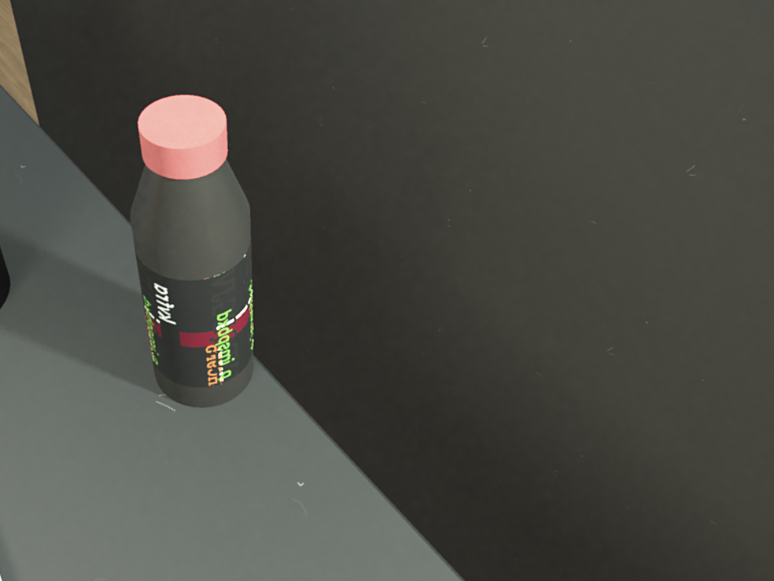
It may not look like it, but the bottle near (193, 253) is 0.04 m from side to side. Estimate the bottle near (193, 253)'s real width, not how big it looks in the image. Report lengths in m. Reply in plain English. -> The true width of the bottle near (193, 253) is 0.04 m.
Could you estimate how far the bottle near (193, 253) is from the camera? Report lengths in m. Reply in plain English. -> Along the camera's viewing axis, the bottle near (193, 253) is 0.3 m out.
